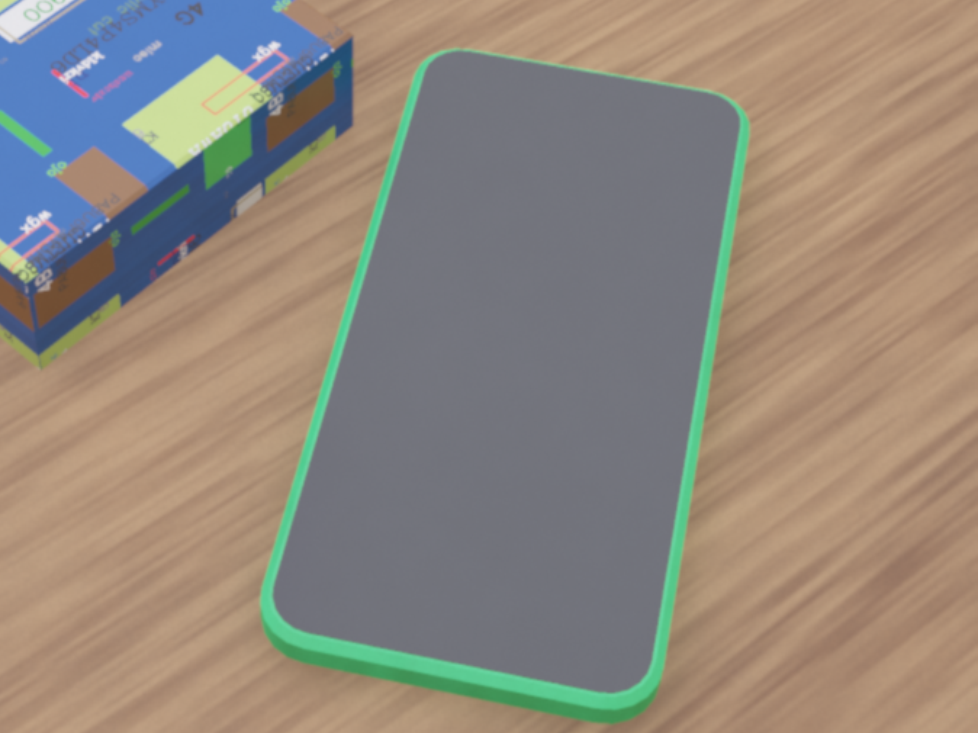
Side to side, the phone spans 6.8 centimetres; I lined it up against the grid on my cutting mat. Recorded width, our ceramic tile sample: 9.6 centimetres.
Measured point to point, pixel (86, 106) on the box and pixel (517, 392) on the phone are 9.7 centimetres apart.
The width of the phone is 6.8 centimetres.
